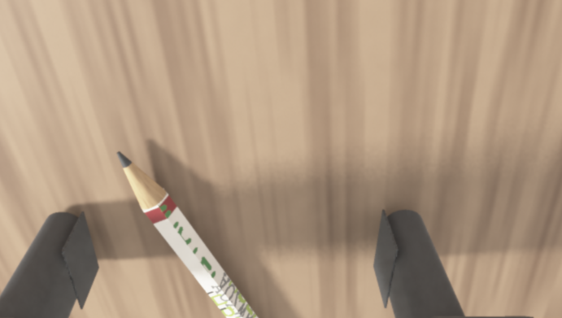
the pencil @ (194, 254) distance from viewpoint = 14 centimetres.
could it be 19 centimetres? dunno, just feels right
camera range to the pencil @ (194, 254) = 14 centimetres.
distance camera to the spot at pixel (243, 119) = 12 centimetres.
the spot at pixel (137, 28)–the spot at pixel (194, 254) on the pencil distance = 7 centimetres.
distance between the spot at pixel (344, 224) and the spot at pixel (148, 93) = 7 centimetres.
